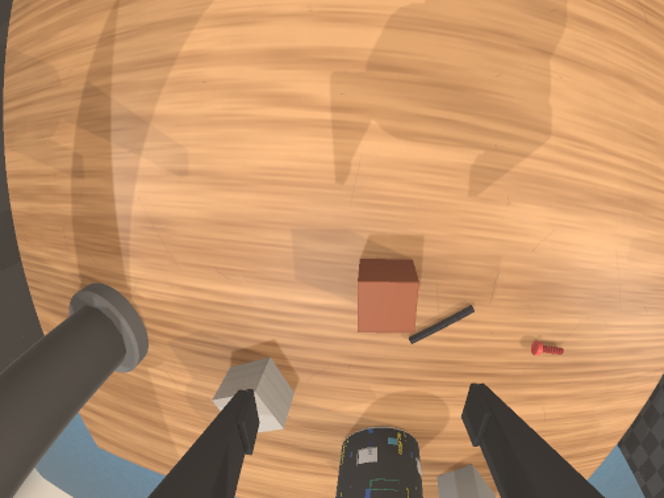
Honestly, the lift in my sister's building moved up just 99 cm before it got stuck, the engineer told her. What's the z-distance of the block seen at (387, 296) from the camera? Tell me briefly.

Close to 19 cm.

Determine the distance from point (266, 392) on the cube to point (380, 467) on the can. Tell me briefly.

approx 11 cm

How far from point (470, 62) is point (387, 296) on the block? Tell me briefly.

About 14.9 cm.

